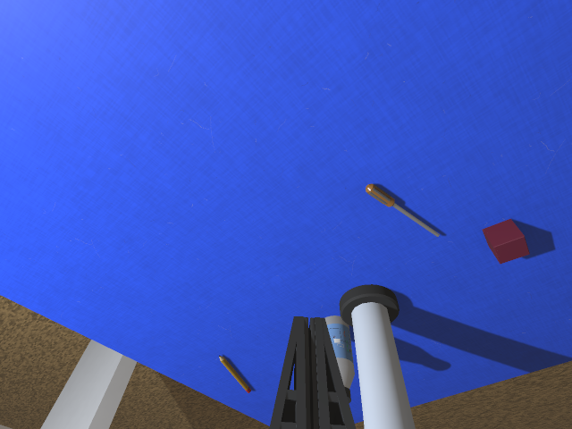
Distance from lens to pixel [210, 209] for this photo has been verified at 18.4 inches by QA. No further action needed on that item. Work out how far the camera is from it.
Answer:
18.4 inches
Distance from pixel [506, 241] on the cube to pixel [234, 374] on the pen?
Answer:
23.2 inches
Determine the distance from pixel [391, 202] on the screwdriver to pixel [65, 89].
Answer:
16.1 inches
